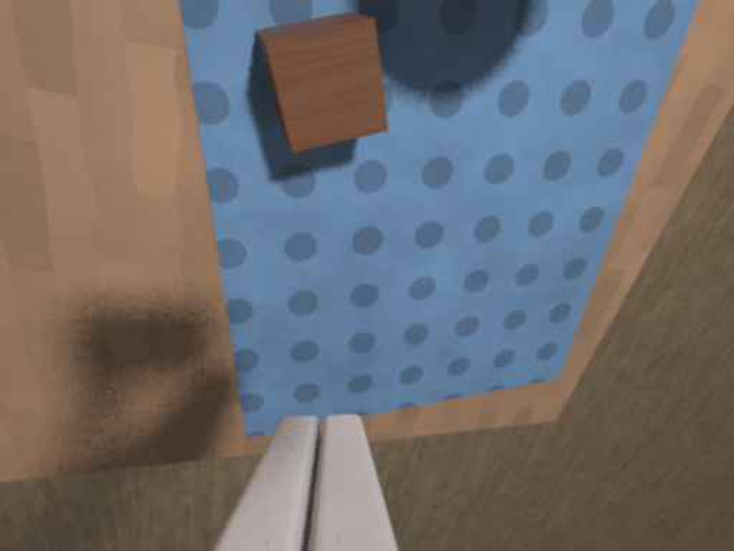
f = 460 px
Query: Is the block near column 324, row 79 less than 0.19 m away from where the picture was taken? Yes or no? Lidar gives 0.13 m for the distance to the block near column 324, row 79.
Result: yes
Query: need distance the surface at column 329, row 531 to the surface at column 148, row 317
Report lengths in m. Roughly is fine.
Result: 0.17 m
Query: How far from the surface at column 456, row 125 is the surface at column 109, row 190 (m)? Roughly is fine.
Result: 0.13 m
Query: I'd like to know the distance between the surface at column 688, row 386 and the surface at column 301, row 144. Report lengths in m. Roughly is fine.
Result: 1.8 m
